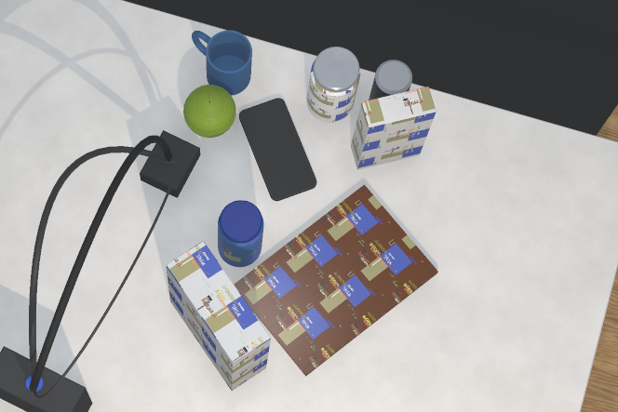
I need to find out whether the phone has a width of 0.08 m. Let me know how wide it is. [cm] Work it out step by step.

Depth ≈ 232.7 cm
Opposite edges: (255, 158), (300, 140)
Apparent size = sqrt((300 - 255)^2 + (158 - 140)^2) = 48 px
Focal length ≈ 1560 px
Physical size = depth * apparent size / focal length = 232.7 * 48 / 1560 = 7.2 cm
